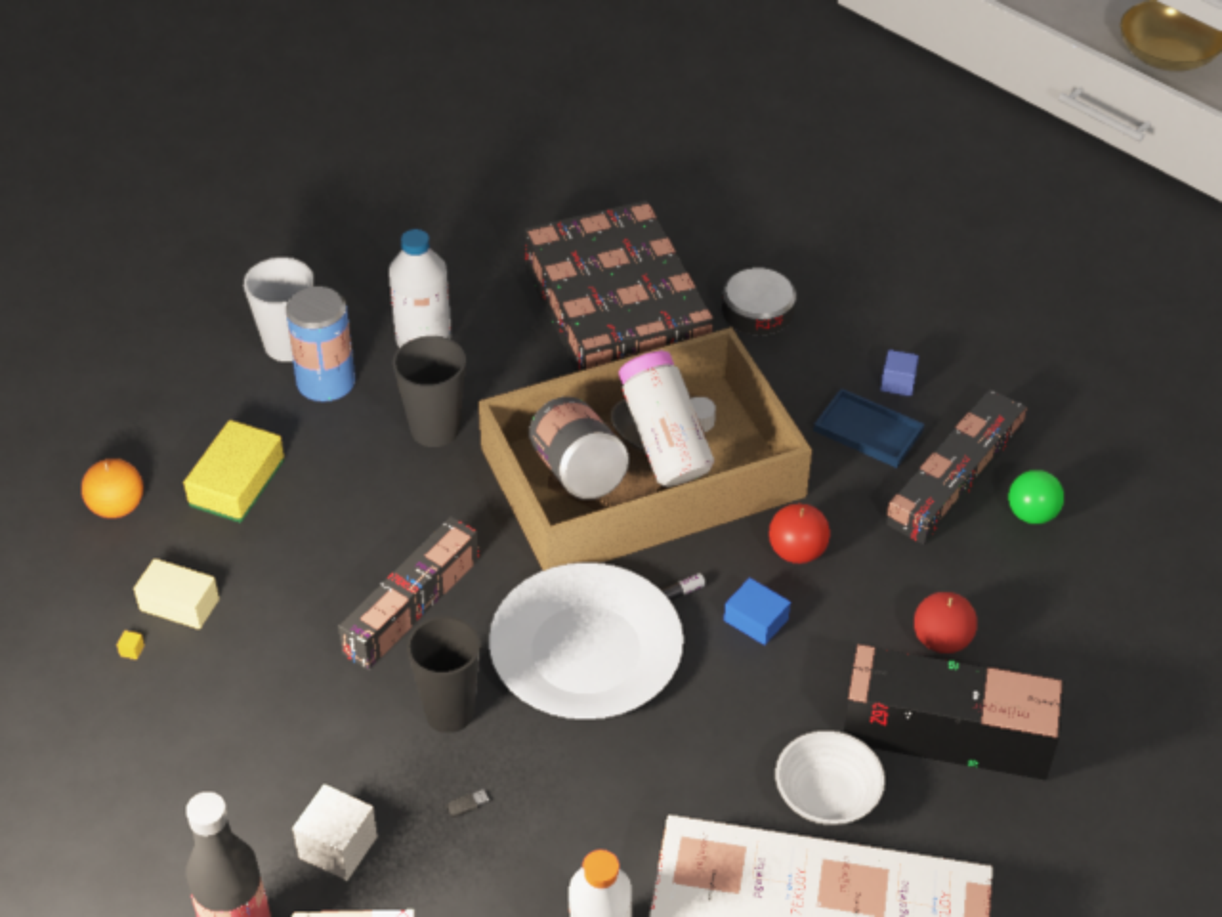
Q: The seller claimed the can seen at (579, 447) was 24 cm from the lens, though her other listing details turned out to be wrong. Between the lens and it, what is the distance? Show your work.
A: Real span ≈ 7.1 cm
Endpoints: (552, 470), (603, 424)
Apparent span = sqrt((603 - 552)^2 + (470 - 424)^2) = 69 px
Focal length ≈ 1990 px
Depth = focal length * real span / apparent span = 1990 * 7.1 / 69 = 204.8 cm
